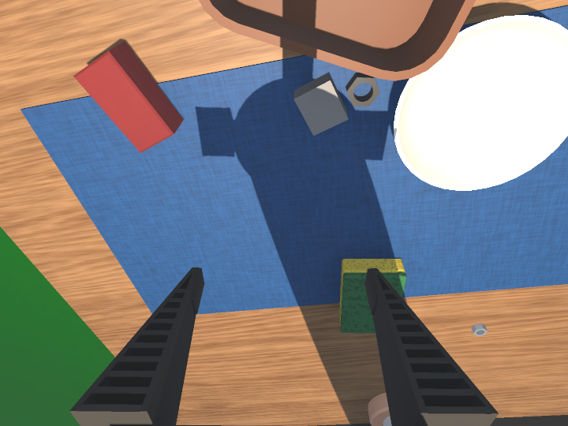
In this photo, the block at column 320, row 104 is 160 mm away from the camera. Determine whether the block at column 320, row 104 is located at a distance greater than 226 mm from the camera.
no

